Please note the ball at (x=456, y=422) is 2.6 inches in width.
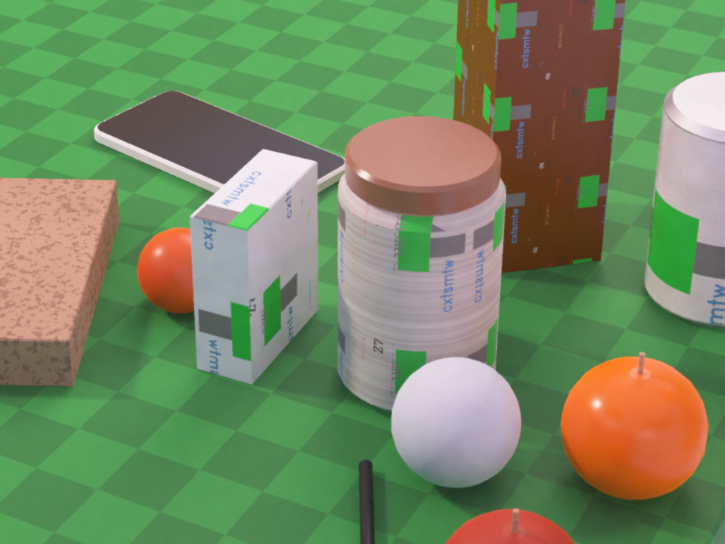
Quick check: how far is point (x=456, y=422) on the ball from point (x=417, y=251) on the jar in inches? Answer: 3.7 inches
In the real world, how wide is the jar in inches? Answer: 3.5 inches
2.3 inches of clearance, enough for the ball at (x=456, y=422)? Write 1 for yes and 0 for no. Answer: 0
